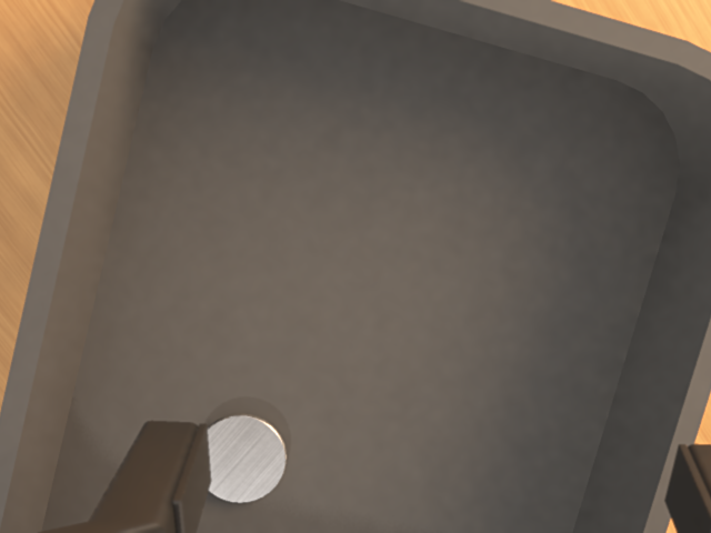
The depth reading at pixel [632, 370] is 0.2 m.
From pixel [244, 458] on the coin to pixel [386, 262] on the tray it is 0.06 m.
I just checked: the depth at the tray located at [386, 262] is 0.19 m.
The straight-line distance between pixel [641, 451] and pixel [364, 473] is 0.06 m.
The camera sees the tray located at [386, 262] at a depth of 0.19 m.
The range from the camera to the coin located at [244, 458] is 0.19 m.
